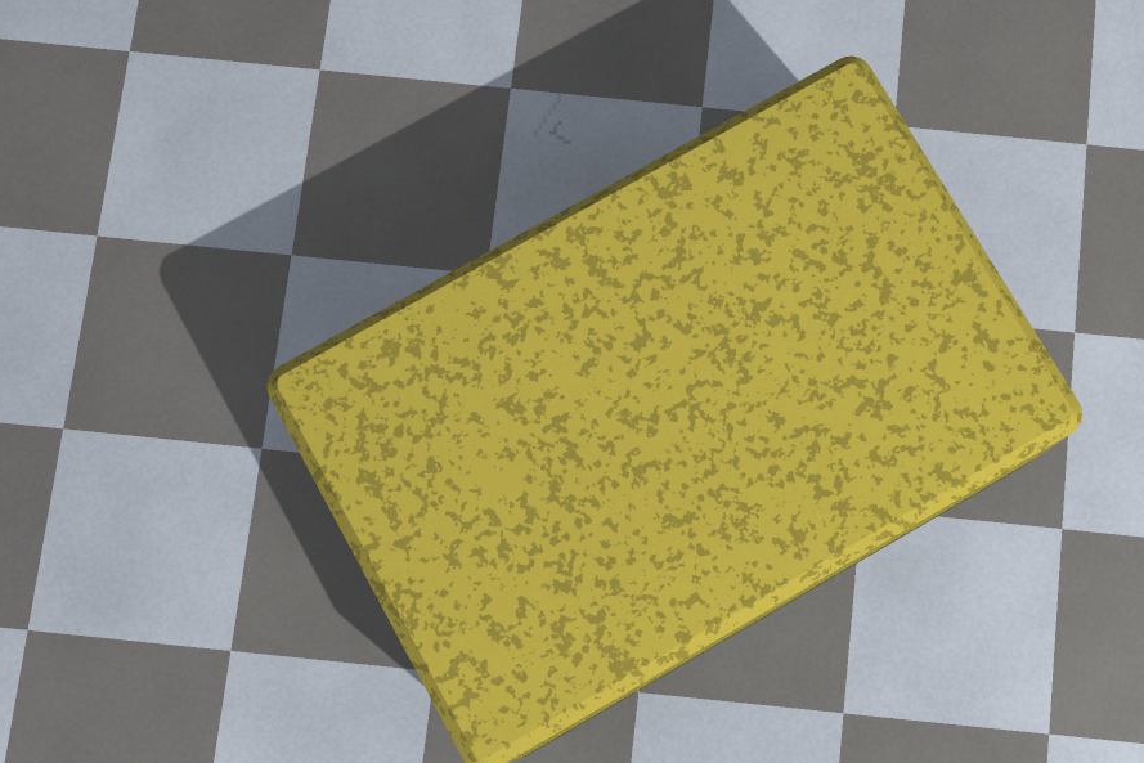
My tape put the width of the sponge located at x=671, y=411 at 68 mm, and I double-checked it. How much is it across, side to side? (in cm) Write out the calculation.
Physical span ≈ 6.8 cm, as given
So the width is 6.8 cm.
